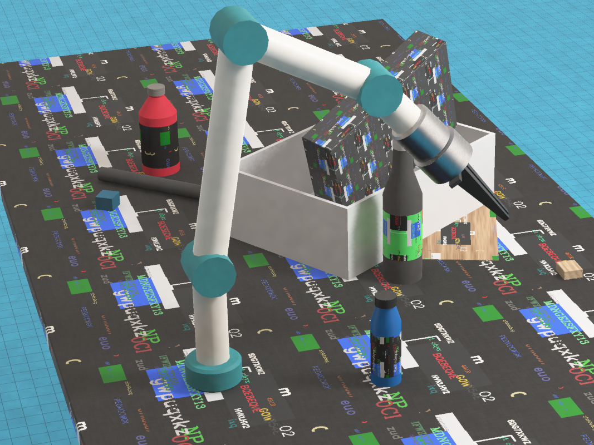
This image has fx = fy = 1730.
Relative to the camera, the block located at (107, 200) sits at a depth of 2.88 m.
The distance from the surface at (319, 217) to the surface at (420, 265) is 0.17 m.
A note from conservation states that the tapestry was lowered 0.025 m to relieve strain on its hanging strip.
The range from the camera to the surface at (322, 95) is 3.35 m.
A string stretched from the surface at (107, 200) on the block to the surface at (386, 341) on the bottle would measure 0.74 m.
